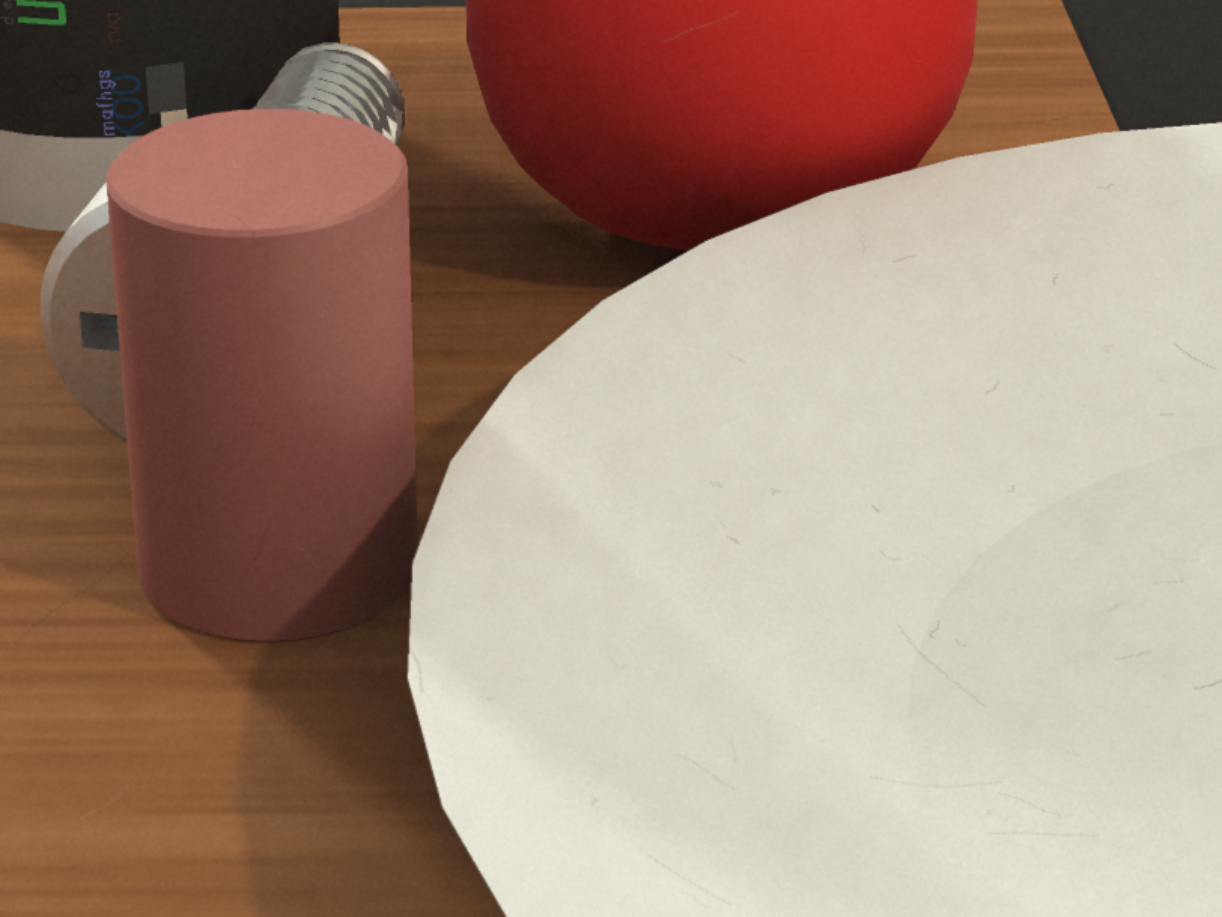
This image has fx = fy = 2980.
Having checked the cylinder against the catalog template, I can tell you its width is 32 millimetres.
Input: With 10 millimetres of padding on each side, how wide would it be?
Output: 52 millimetres.
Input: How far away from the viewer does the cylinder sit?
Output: 318 millimetres.
